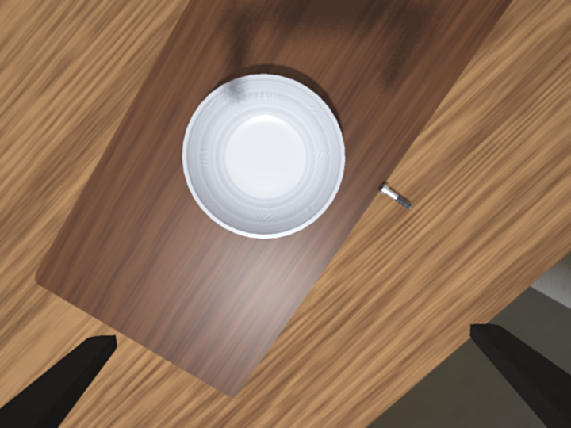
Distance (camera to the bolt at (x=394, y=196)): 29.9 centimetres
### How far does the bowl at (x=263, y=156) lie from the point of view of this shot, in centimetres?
It's 29.8 centimetres away.

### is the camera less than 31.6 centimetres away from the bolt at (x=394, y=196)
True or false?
True.

